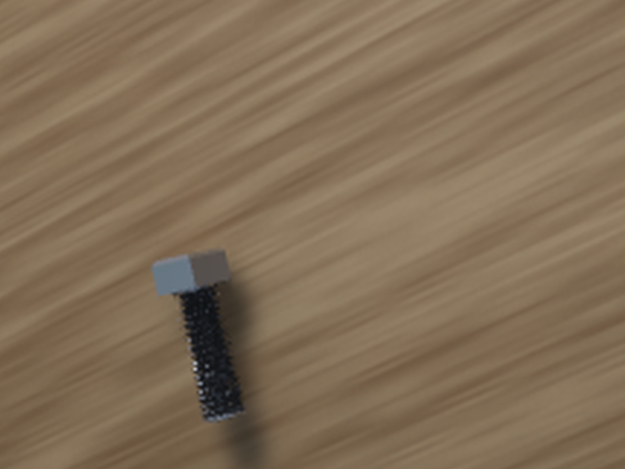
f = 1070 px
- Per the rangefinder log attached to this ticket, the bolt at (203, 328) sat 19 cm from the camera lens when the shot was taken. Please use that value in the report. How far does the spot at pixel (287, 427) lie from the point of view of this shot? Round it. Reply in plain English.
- The distance from the camera to the spot at pixel (287, 427) is 19 cm.
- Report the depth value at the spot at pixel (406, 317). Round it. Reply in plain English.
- The camera depth at the spot at pixel (406, 317) is 19 cm.
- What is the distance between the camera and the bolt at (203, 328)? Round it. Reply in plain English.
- The distance between the lens and the bolt at (203, 328) is 19 cm.
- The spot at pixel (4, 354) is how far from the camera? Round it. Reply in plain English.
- The range from the camera to the spot at pixel (4, 354) is 22 cm.
